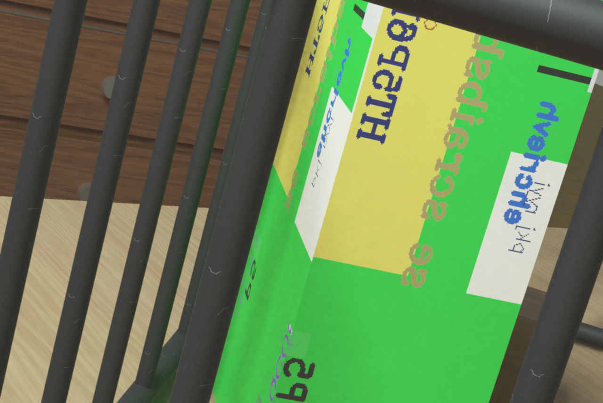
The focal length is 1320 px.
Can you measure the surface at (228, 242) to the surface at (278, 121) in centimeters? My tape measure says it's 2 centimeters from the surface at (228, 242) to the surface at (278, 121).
2 centimeters.
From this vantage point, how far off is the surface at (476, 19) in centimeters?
18.5 centimeters.
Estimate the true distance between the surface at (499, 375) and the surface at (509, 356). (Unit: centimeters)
0.9 centimeters.
